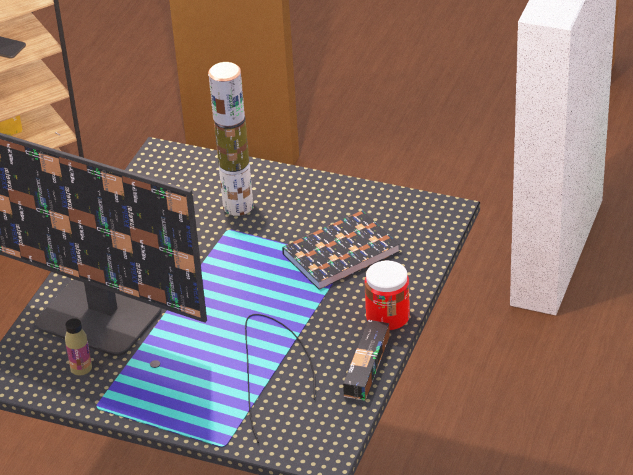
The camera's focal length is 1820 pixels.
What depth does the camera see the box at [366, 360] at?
3.53 m.
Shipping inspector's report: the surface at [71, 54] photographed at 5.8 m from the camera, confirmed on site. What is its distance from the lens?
5.8 m.
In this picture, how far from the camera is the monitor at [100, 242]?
3.5 m.
